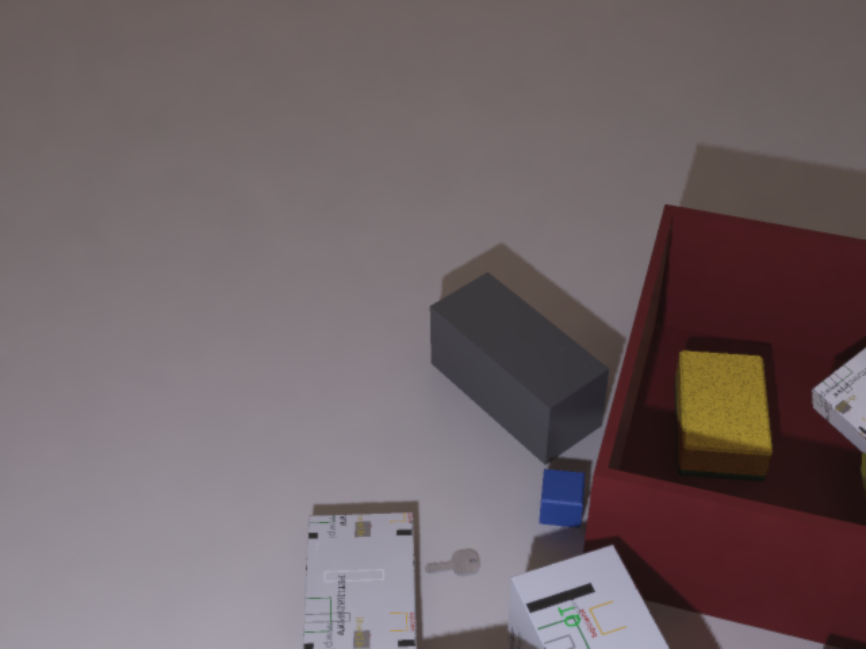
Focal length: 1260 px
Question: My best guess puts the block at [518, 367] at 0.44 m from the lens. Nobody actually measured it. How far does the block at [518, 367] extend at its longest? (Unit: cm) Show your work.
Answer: Depth ≈ 93.1 cm
Opposite edges: (444, 299), (593, 431)
Apparent span = √((593 − 444)² + (431 − 299)²) = 199 px
Physical span = depth × apparent span / focal length = 93.1 × 199 / 1260 = 14.7 cm
